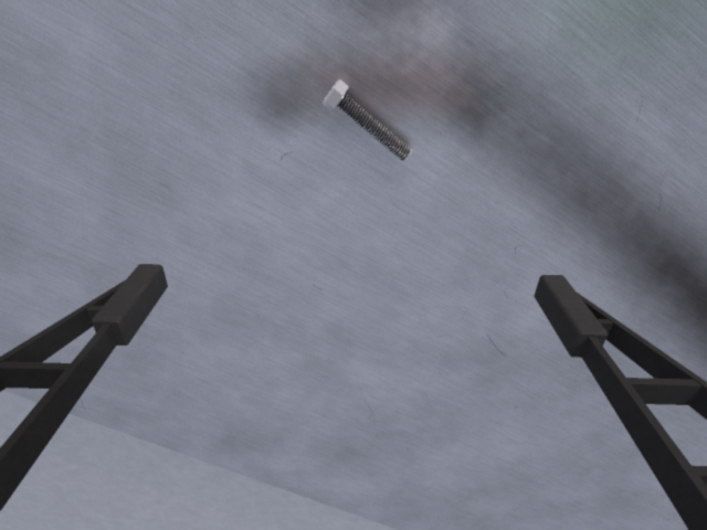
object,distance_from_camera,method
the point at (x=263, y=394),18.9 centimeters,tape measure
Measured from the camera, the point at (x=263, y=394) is 18.9 centimeters away.
